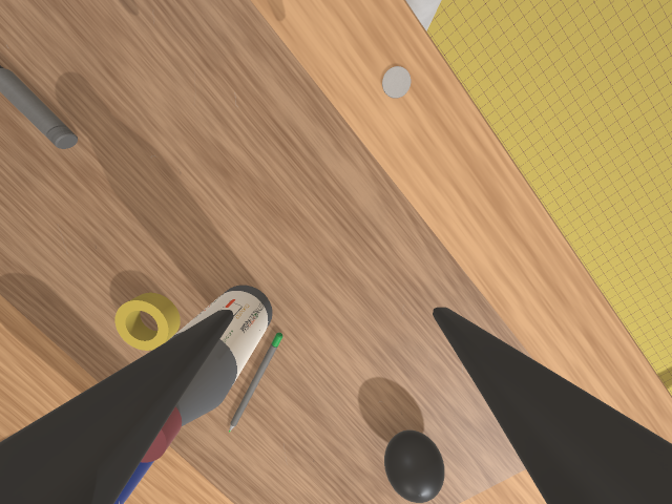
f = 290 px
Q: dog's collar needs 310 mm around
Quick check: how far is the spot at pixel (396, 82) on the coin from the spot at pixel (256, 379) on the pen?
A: about 301 mm
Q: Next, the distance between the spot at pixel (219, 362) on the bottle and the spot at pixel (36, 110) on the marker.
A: about 258 mm
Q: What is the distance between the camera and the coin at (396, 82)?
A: about 224 mm
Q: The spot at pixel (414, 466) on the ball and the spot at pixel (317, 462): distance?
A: about 121 mm
